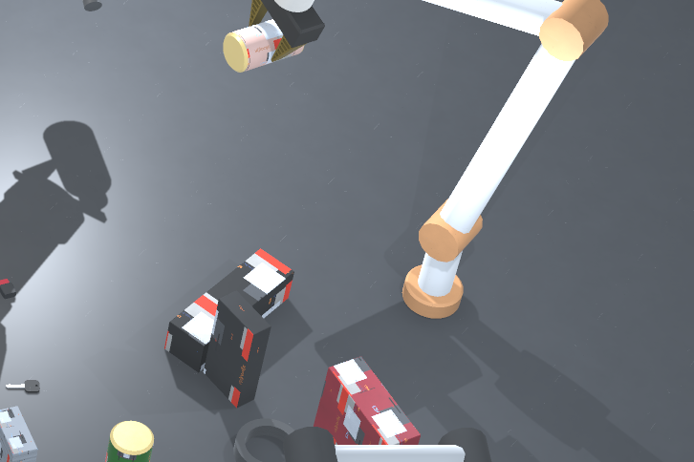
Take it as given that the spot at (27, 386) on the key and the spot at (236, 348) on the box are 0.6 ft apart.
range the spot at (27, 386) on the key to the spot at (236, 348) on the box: 0.6 ft
